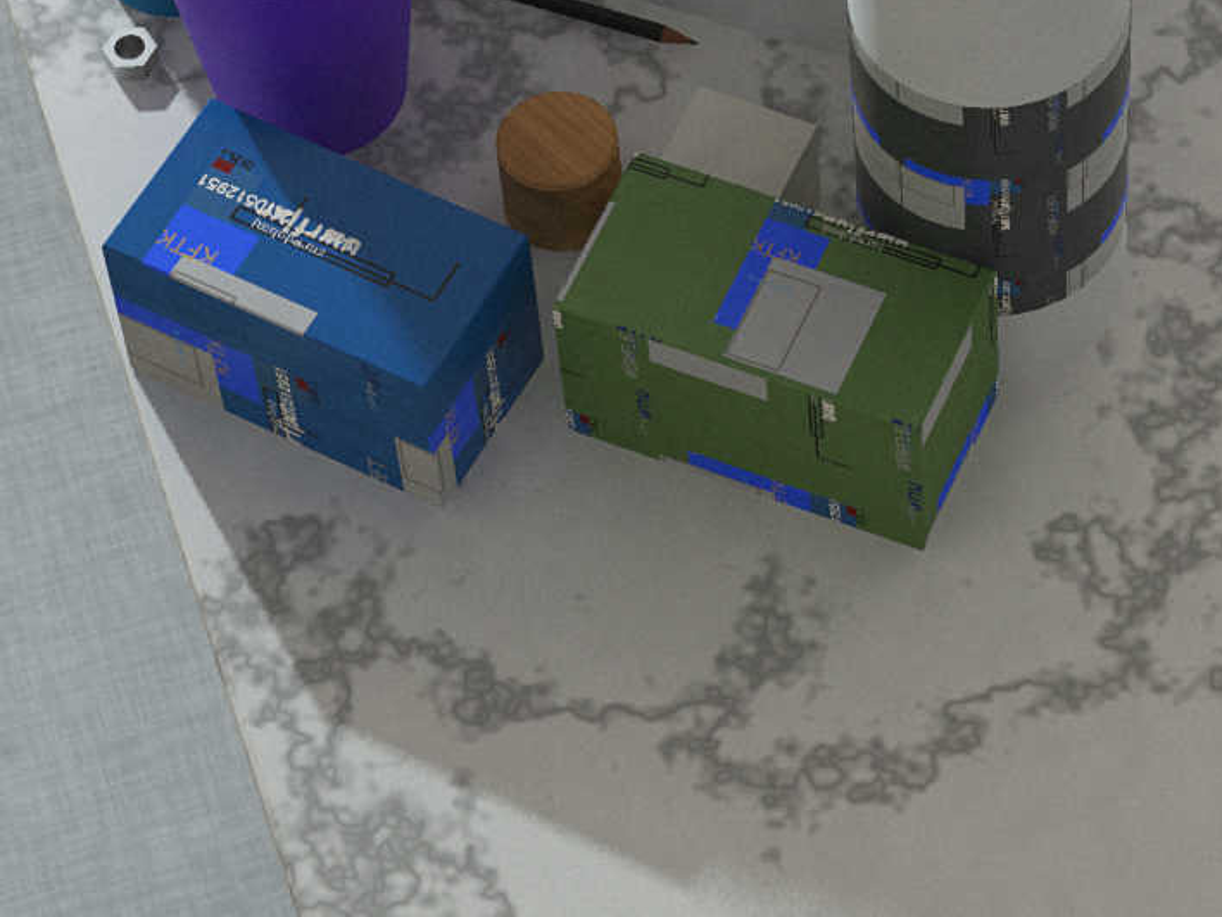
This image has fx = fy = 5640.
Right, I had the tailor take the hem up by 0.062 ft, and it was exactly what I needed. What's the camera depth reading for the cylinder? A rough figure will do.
6 ft
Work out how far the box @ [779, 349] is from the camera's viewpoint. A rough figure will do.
6 ft
